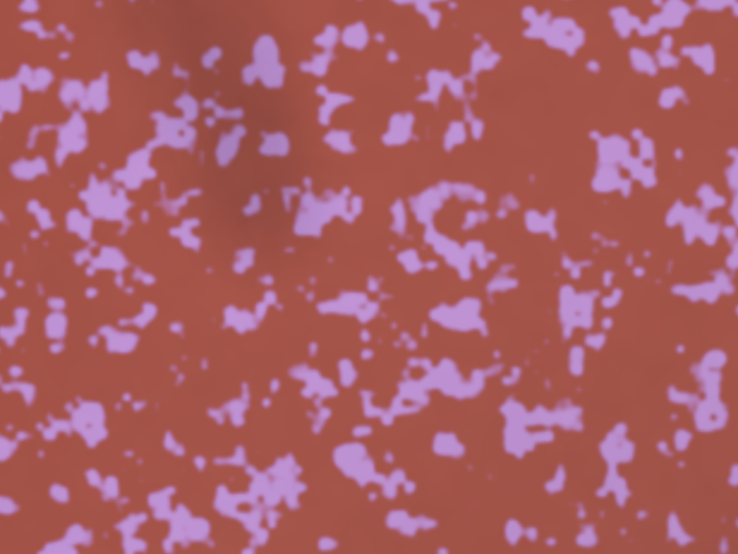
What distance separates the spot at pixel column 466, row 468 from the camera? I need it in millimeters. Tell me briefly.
The distance from the camera to the spot at pixel column 466, row 468 is 220 mm.
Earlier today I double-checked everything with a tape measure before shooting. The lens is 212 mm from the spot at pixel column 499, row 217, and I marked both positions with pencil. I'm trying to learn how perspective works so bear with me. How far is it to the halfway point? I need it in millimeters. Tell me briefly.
That comes to 106 mm.
